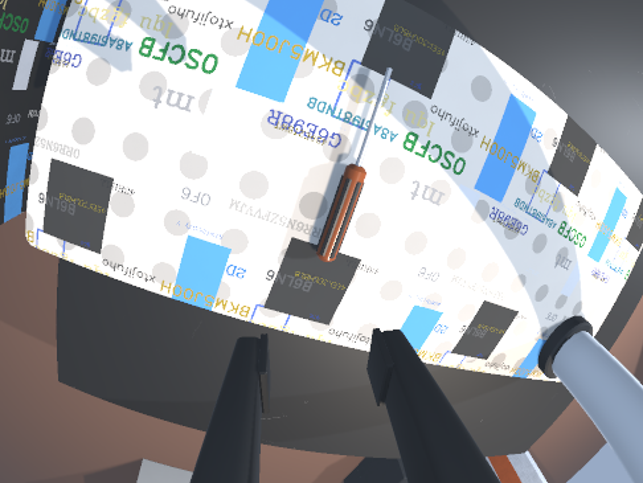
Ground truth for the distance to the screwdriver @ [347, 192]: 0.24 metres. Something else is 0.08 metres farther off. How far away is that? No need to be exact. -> It works out to 0.32 metres.
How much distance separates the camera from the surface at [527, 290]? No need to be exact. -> 0.33 metres.
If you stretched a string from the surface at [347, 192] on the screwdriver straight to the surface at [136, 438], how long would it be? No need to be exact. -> Straight line: 1.79 metres.
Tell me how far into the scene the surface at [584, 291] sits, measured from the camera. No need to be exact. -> Depth: 0.35 metres.
